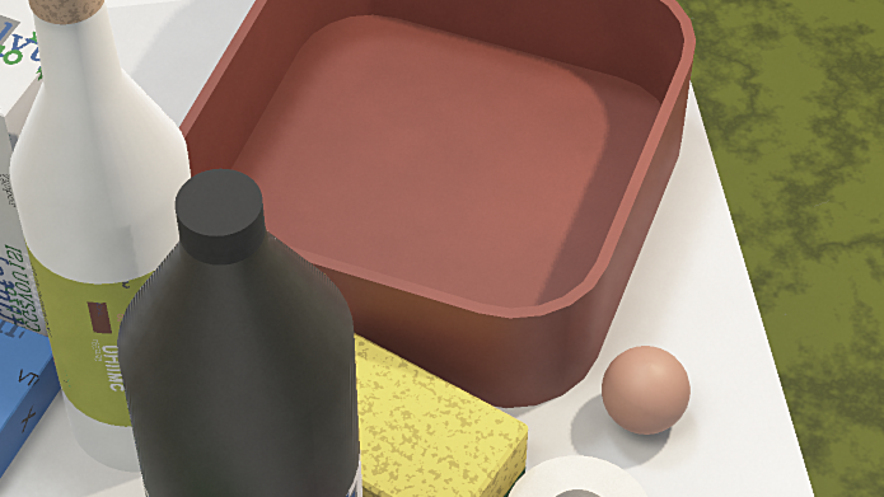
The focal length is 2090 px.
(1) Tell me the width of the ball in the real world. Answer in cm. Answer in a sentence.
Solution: I'd put it at 4.2 cm.
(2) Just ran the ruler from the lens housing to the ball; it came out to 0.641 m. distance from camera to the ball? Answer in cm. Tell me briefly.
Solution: From what you told me, 64.1 cm.
